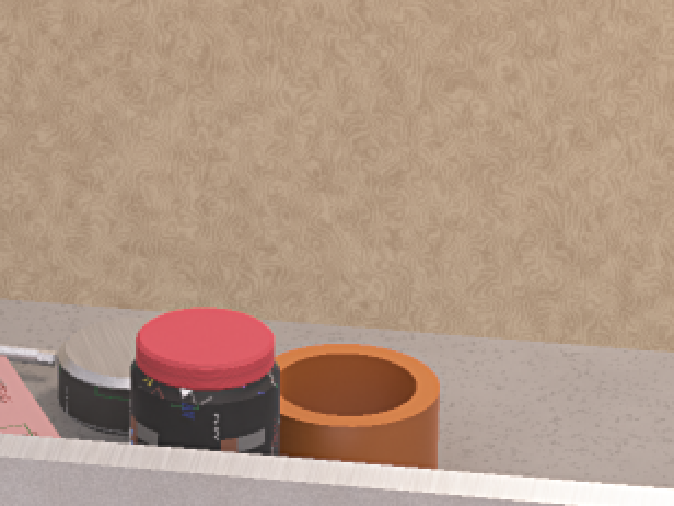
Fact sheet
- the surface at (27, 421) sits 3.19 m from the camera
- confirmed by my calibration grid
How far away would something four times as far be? 12.76 m
